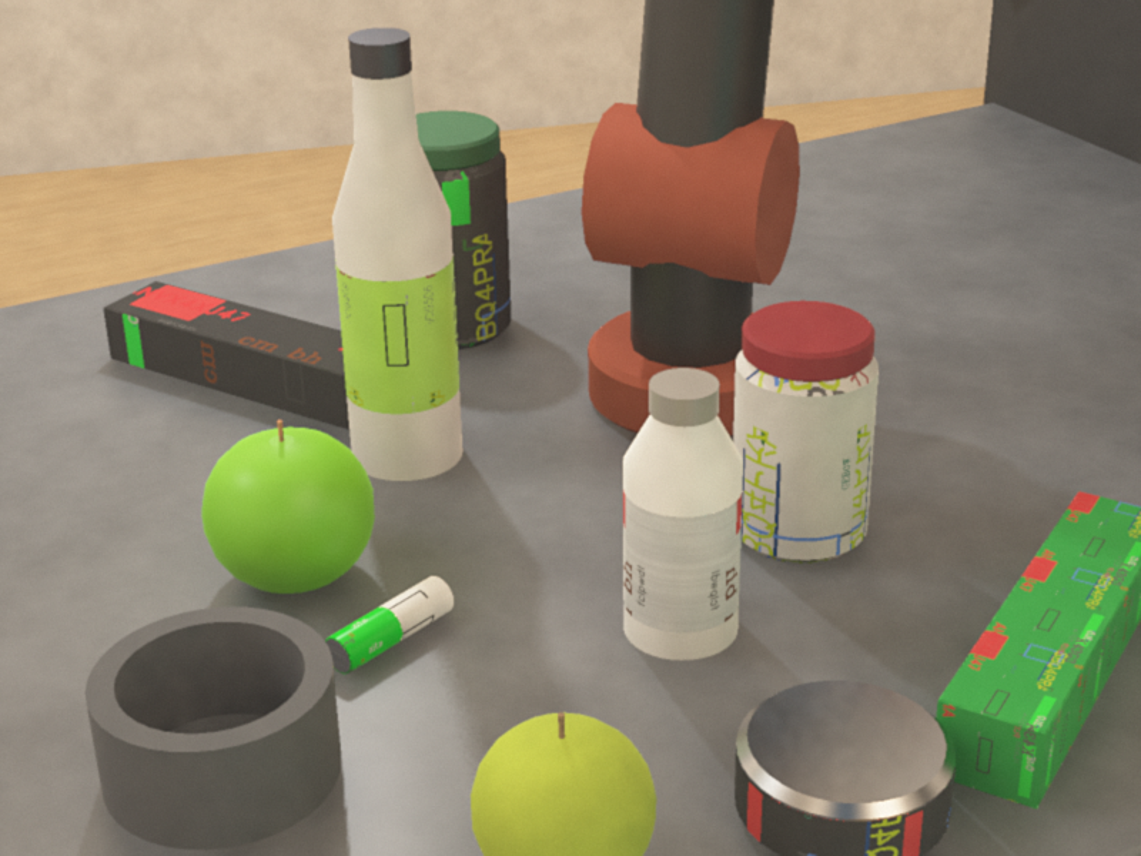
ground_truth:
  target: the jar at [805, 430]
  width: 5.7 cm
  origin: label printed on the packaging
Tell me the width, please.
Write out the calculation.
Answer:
True span ≈ 5.7 cm, as given
Answer: 5.7 cm
